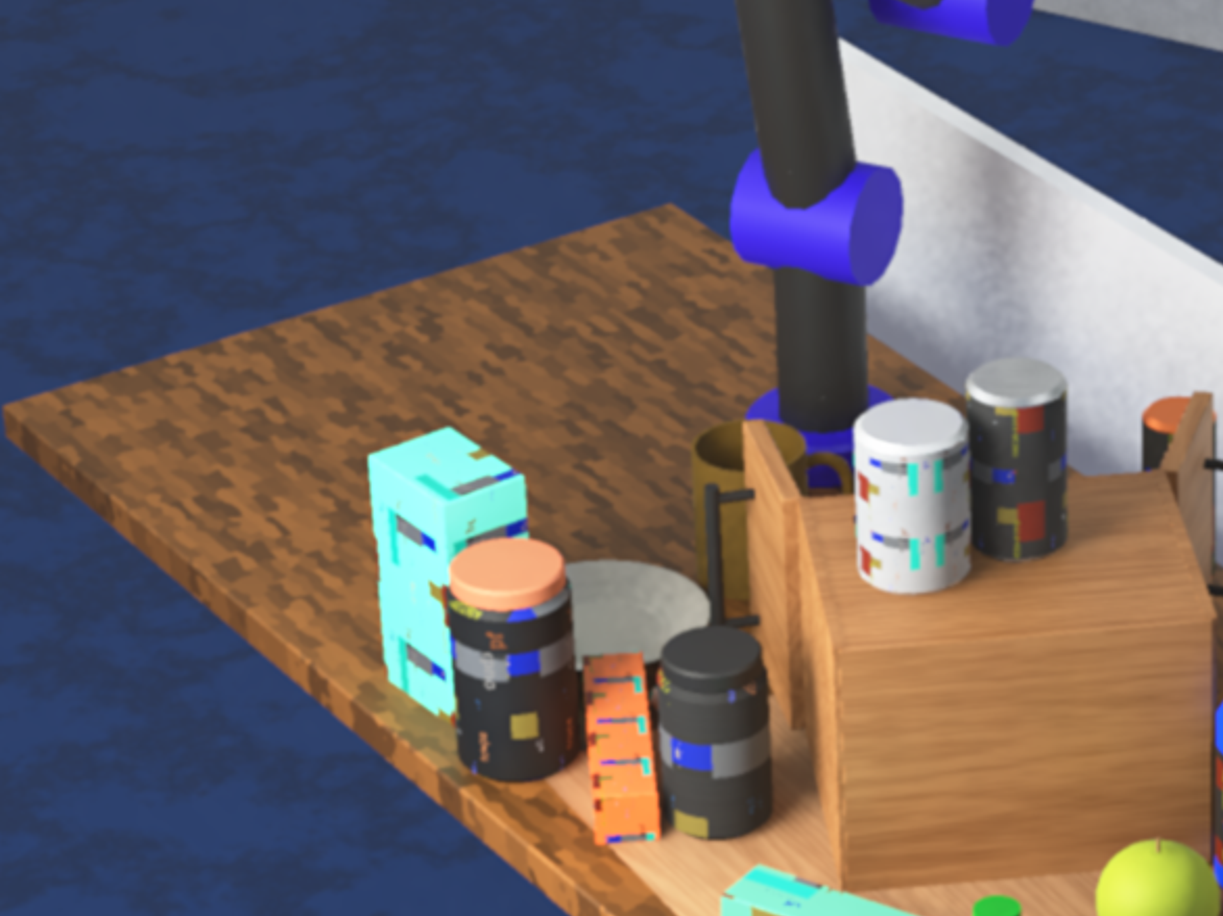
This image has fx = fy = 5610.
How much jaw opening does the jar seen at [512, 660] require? ~0.08m.
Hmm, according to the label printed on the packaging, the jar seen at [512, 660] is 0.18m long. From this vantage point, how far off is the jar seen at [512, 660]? ~4.09m.
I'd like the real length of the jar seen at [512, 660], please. 0.18m.
